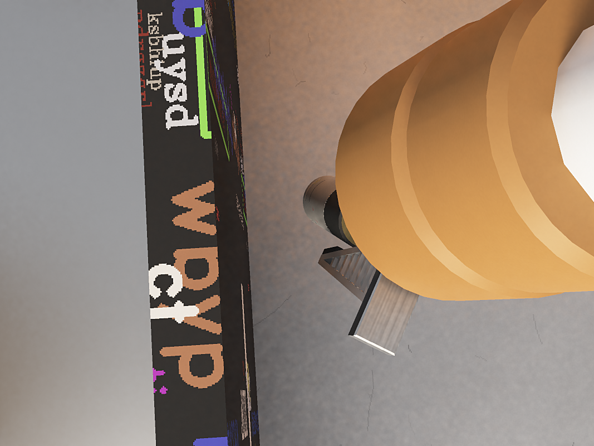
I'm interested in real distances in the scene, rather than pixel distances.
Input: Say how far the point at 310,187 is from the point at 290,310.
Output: 154 millimeters.
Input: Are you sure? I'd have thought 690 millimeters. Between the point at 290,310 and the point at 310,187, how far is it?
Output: 154 millimeters.
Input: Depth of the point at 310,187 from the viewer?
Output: 424 millimeters.
